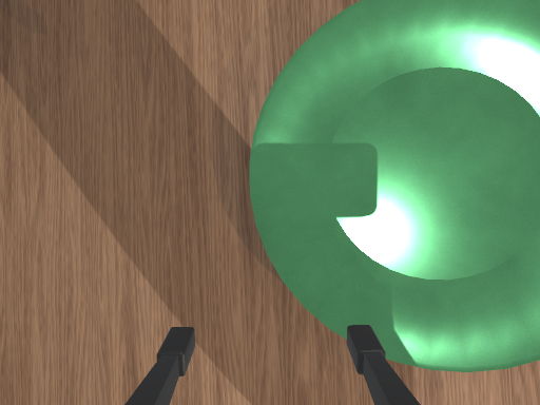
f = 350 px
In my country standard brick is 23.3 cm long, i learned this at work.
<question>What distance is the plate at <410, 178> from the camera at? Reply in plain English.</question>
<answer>21.1 cm.</answer>
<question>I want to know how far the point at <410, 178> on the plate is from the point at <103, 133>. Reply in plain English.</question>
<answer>They're about 22.2 cm apart.</answer>
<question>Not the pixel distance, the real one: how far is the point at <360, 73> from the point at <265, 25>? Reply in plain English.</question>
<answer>Looks like 7.6 cm.</answer>
